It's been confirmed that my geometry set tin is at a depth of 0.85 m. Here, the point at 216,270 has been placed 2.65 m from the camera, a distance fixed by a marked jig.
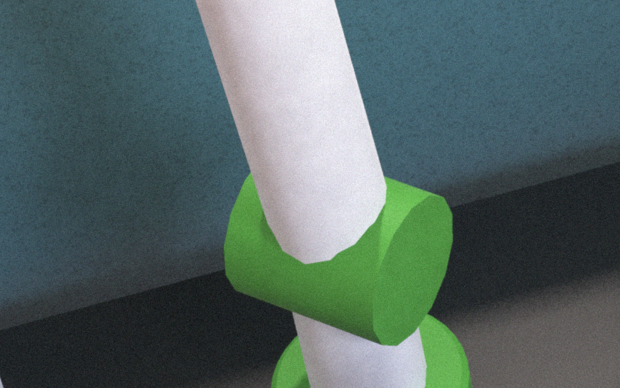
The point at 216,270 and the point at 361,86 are 0.18 m apart.
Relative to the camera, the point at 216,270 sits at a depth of 2.65 m.
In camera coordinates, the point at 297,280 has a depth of 2.32 m.
